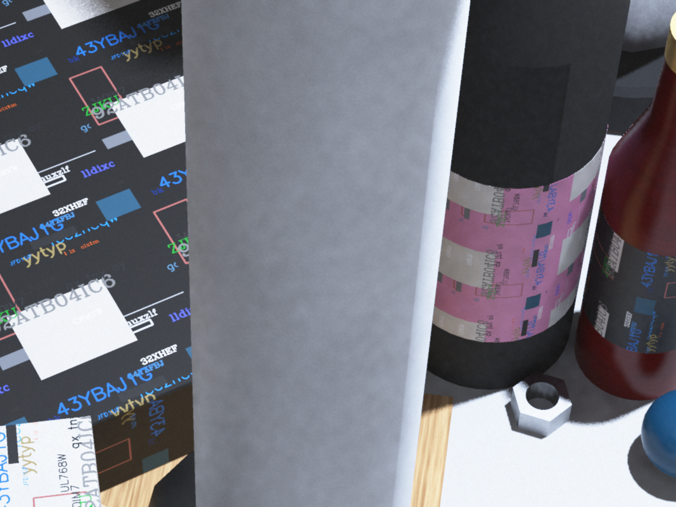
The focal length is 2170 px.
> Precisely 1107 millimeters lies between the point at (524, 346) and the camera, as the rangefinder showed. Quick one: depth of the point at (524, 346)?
That's given as 1107 millimeters.
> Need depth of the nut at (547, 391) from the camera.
1124 millimeters.
